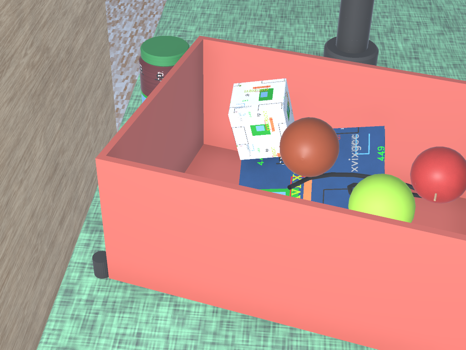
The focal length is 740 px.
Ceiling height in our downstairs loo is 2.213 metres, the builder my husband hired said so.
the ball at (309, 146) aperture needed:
0.065 metres
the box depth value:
0.88 metres
